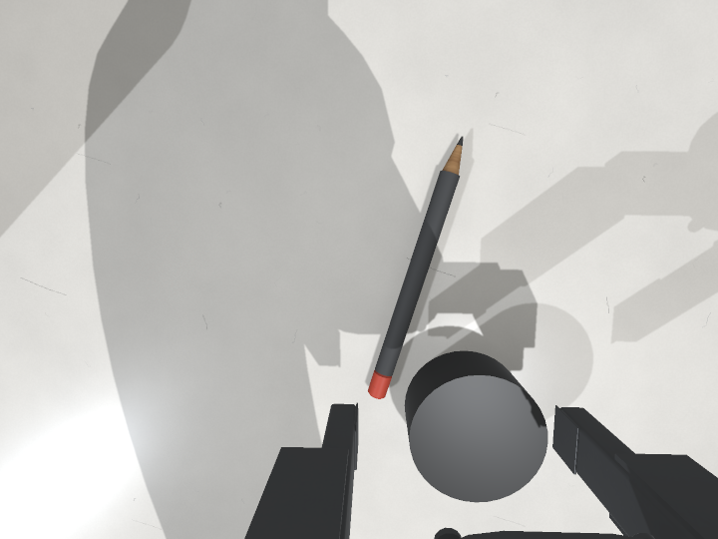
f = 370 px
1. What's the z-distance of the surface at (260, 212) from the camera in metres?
0.165 meters.
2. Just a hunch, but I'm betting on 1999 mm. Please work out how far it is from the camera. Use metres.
0.165 meters.
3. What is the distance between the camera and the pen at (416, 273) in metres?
0.156 meters.
